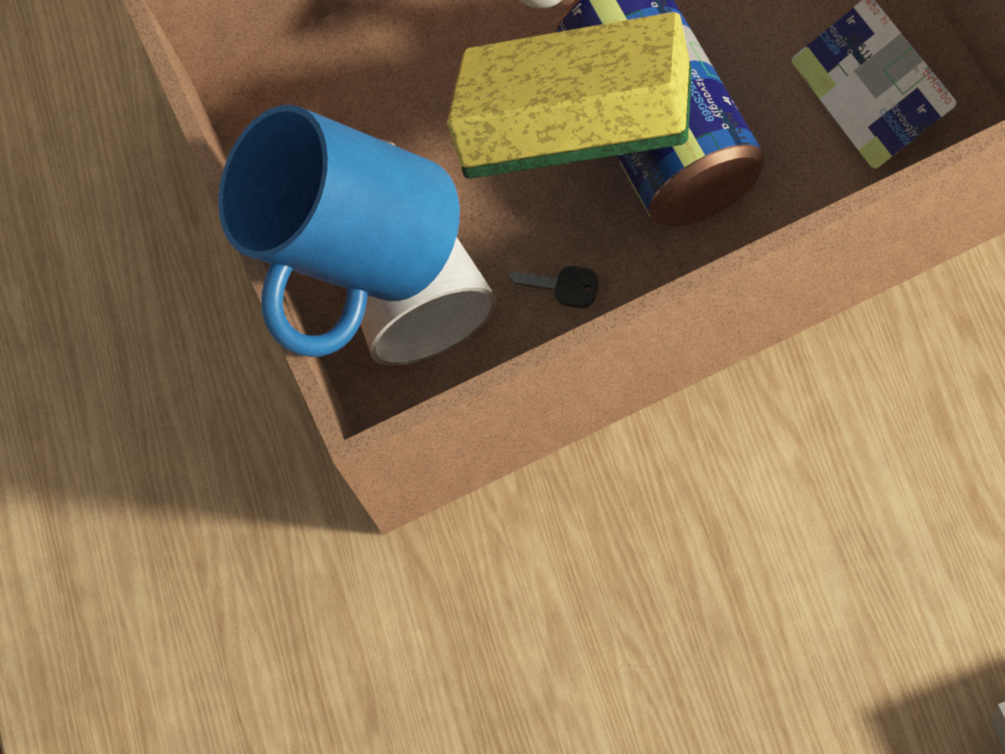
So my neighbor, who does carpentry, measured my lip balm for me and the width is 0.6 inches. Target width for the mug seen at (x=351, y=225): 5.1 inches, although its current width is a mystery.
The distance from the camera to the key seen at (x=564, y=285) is 40.6 inches.
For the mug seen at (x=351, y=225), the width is 4.2 inches.
